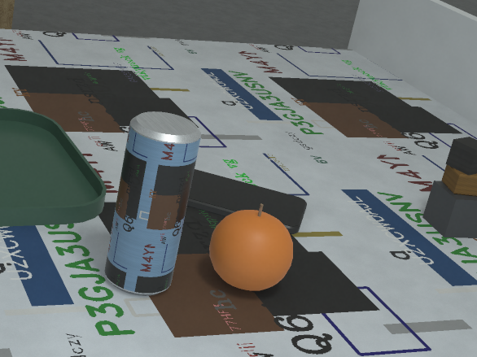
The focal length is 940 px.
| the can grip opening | 5 centimeters |
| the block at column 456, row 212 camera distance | 89 centimeters |
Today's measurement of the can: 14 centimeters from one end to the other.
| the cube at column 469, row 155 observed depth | 89 centimeters |
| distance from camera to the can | 68 centimeters |
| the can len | 14 centimeters |
